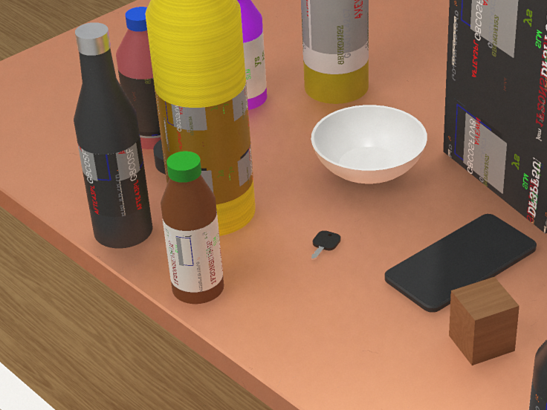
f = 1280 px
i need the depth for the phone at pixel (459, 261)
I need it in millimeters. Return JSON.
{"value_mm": 1245}
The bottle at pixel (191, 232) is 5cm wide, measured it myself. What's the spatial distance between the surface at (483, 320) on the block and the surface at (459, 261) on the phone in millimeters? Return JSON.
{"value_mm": 145}
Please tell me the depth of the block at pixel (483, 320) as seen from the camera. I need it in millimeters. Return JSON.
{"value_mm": 1160}
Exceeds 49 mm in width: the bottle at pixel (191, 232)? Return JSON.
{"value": true}
